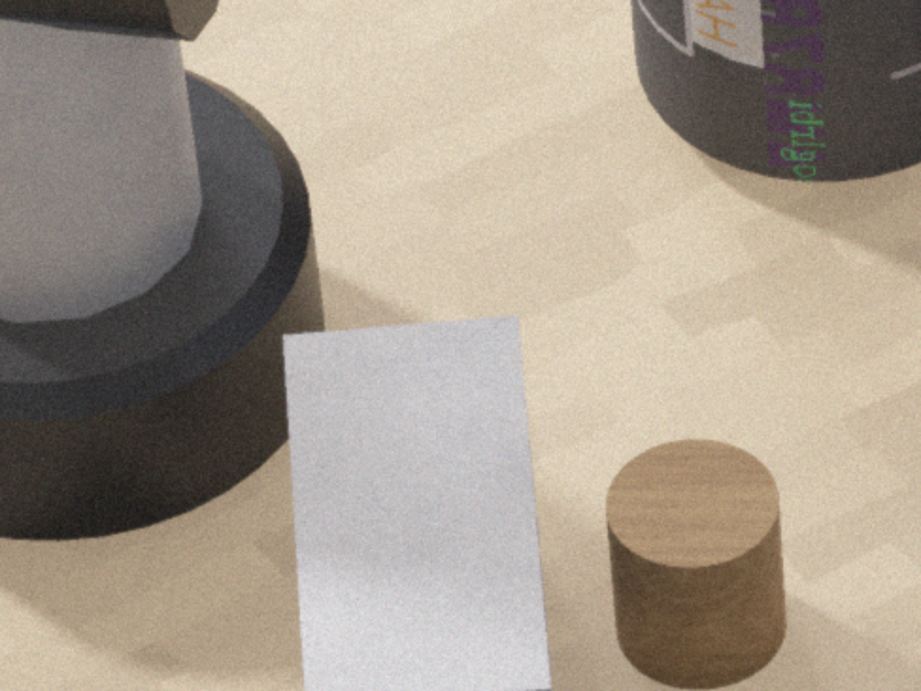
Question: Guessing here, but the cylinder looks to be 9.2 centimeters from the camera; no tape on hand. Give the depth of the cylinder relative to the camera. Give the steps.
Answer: Real span ≈ 3.7 cm
Endpoints: (687, 441), (705, 688)
Span in pixels = √((705 - 687)² + (688 - 441)²) = 248 px
Focal length ≈ 7580 px
Depth = focal length × real span / span in pixels = 7580 × 3.7 / 248 = 113.1 cm
